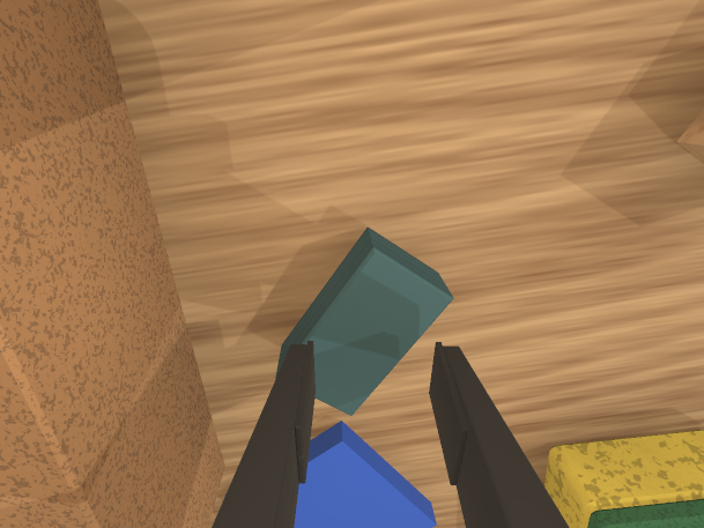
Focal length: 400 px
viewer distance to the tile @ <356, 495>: 0.132 metres
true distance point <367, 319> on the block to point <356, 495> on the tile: 0.073 metres
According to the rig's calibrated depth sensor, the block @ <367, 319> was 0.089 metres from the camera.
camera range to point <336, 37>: 0.08 metres
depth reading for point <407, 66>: 0.083 metres
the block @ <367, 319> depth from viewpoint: 0.089 metres
